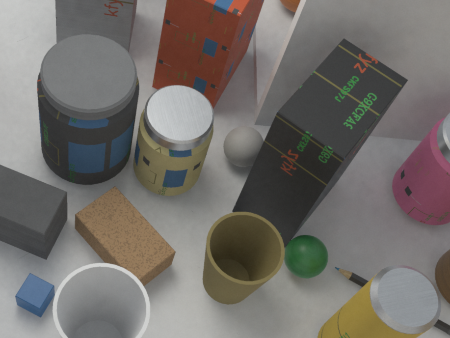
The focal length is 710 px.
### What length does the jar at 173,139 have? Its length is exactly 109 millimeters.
The overall length of the jar at 173,139 works out to 109 millimeters.

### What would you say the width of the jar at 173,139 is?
The physical width of the jar at 173,139 comes out to 64 millimeters.

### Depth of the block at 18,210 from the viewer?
The scene depth at the block at 18,210 is 613 millimeters.

